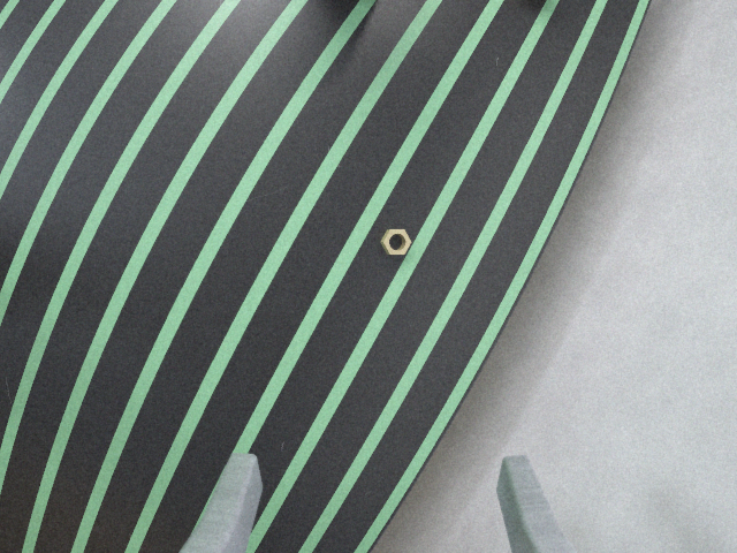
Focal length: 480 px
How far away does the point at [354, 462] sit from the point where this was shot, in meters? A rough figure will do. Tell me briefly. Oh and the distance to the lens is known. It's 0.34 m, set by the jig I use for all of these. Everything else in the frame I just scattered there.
0.34 m, as you mentioned.

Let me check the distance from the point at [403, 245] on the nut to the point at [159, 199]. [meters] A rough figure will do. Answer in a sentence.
I get 0.17 m.

